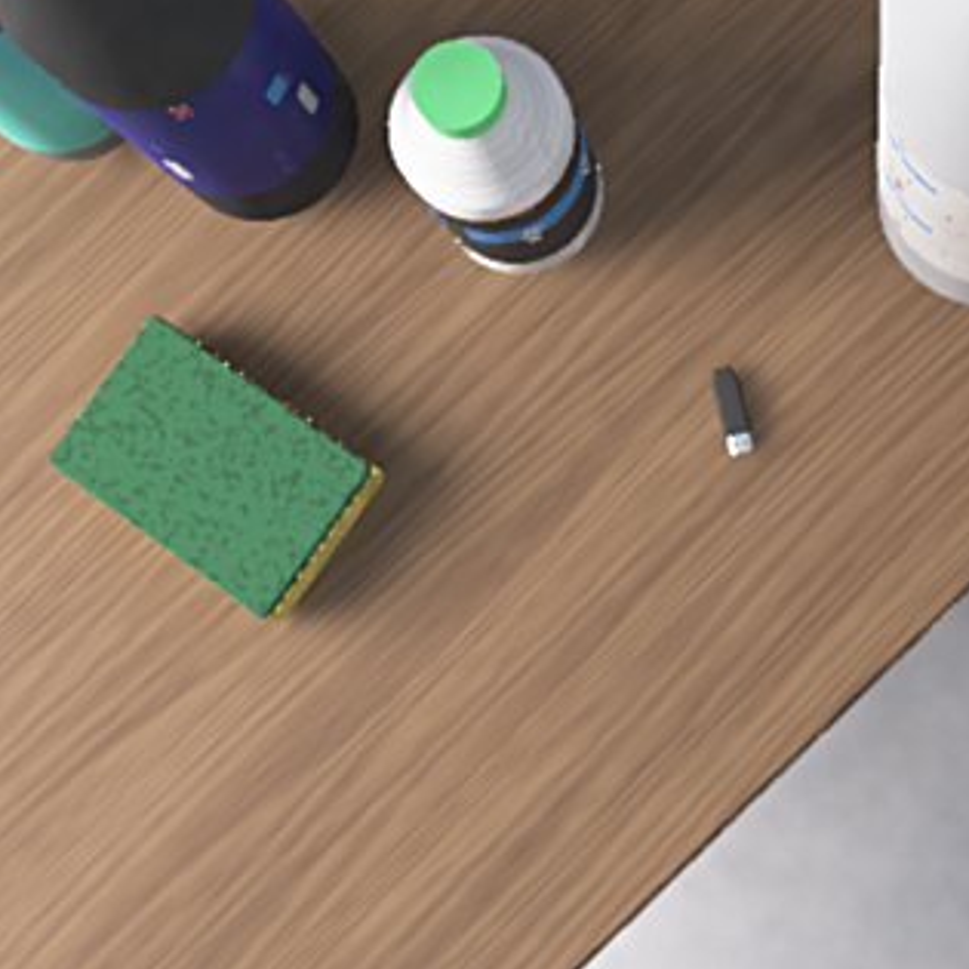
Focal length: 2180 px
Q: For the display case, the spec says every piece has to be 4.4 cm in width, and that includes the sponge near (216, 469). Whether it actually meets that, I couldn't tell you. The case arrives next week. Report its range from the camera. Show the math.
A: Physical size: about 6.9 cm
Endpoints: (160, 545), (270, 394)
Size in pixels = sqrt((270 - 160)^2 + (545 - 394)^2) = 187 px
Depth = focal length * physical size / size in pixels = 2180 * 6.9 / 187 = 80.4 cm
